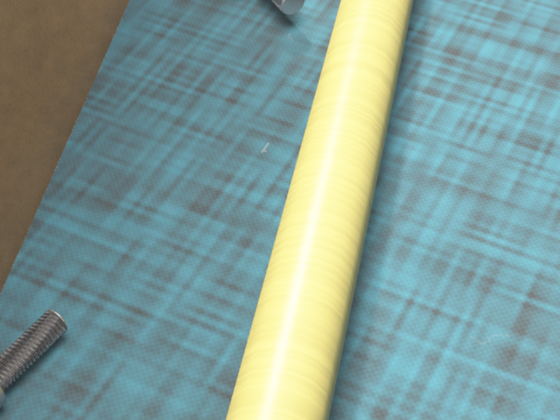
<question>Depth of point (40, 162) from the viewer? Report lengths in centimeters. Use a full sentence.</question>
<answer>Measured from the camera, point (40, 162) is 35.5 cm away.</answer>
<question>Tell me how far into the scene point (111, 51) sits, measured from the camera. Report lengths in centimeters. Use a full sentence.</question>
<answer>Point (111, 51) has a depth from the camera of 41.1 cm.</answer>
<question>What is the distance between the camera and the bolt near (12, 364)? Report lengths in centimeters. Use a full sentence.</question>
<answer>The bolt near (12, 364) sits 30.6 cm from the camera.</answer>
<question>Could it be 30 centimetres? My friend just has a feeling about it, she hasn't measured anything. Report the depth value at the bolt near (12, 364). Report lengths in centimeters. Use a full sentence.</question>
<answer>The distance between the lens and the bolt near (12, 364) is 30.6 cm.</answer>
